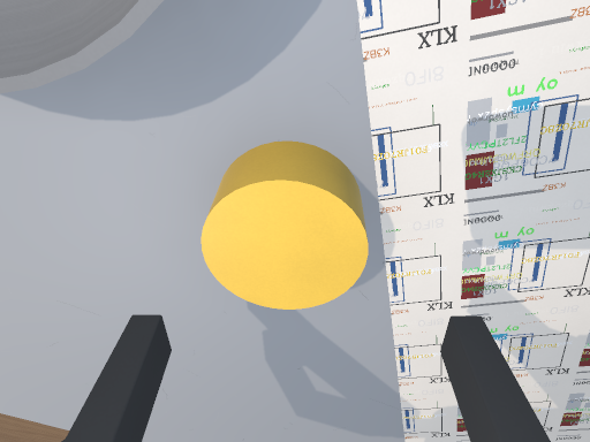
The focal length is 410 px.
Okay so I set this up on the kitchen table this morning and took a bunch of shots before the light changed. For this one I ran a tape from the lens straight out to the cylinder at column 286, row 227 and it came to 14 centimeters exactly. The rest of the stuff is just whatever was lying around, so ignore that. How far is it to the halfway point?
Going by the figure you gave, it's 7 centimeters.
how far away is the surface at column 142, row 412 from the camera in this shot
The camera is 11.5 centimeters from the surface at column 142, row 412.
